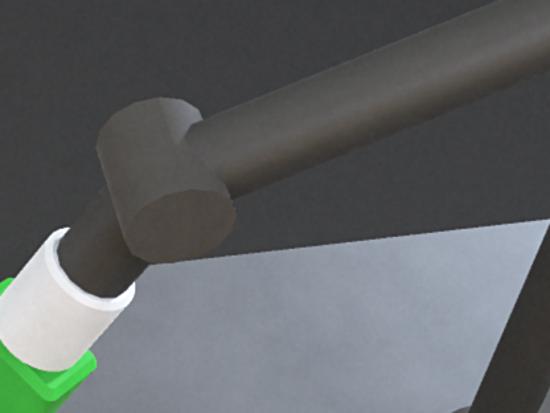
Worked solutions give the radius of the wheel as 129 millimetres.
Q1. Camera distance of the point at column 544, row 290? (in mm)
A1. 1089

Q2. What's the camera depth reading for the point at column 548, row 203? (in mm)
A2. 2664

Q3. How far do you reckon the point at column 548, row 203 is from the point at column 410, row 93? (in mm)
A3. 1802

